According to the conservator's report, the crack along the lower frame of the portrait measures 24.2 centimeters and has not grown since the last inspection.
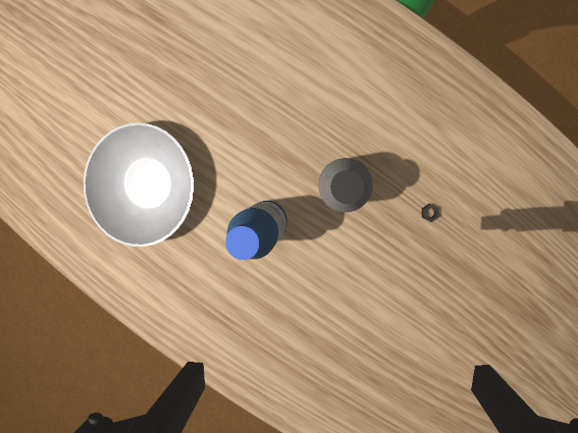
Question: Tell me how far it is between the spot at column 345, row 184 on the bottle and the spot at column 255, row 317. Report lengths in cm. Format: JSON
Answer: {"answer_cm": 24.4}

